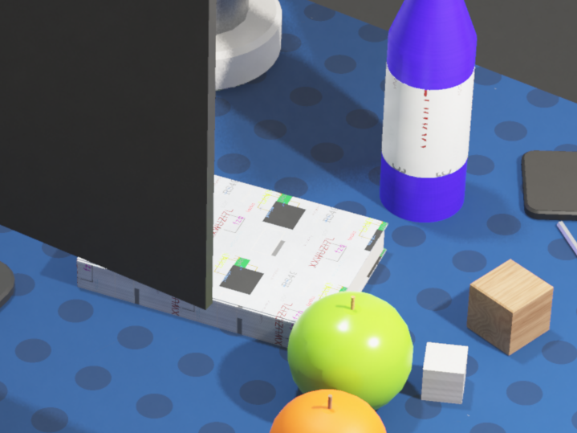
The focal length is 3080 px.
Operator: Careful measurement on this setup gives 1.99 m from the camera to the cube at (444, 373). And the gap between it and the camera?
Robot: 1.99 m
